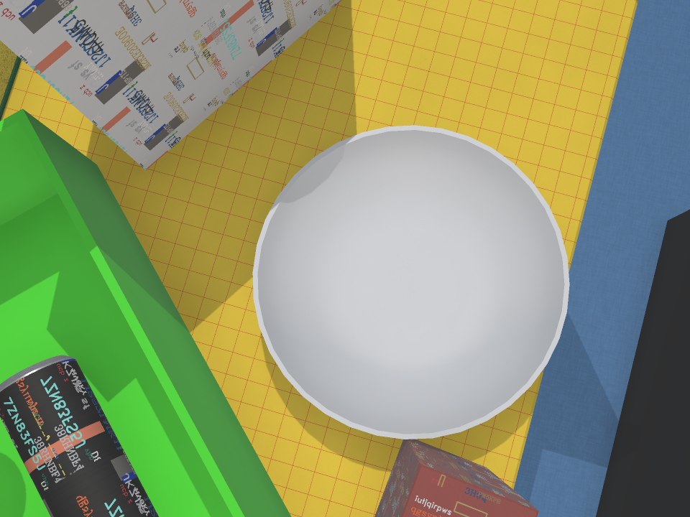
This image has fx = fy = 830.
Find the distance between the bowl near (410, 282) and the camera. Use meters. 0.534m
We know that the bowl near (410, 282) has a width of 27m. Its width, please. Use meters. It looks closer to 0.188m, so I'd double-check that 27m.
